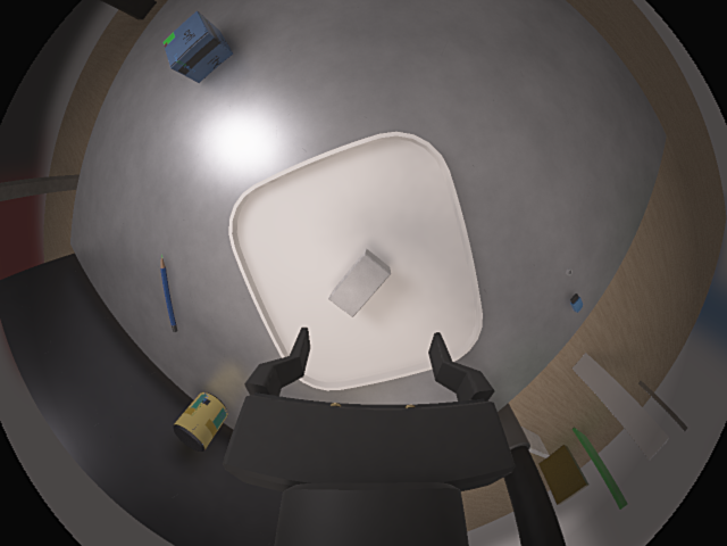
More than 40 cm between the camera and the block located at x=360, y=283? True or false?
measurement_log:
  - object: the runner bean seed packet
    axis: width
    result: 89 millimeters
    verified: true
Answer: False
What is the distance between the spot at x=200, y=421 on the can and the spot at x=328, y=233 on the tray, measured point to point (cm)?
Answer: The 3D distance between the spot at x=200, y=421 on the can and the spot at x=328, y=233 on the tray comes to 40.7 cm.
